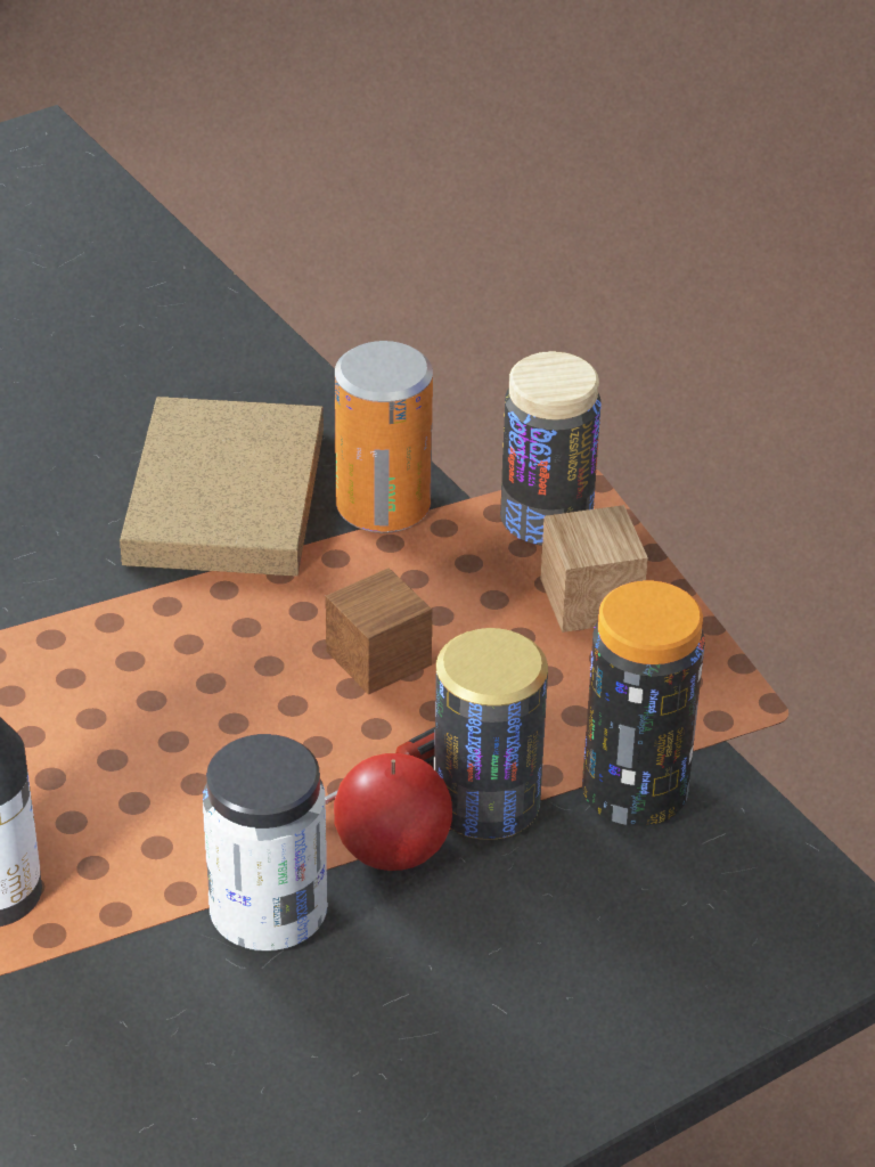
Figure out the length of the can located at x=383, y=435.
Roughly 0.13 m.

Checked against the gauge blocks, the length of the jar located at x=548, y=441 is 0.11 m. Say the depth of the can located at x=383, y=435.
The camera is 1.76 m from the can located at x=383, y=435.

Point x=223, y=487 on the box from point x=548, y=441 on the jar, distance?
0.23 m

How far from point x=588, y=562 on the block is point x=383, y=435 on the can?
Straight line: 0.16 m.

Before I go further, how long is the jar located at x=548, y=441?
0.11 m.

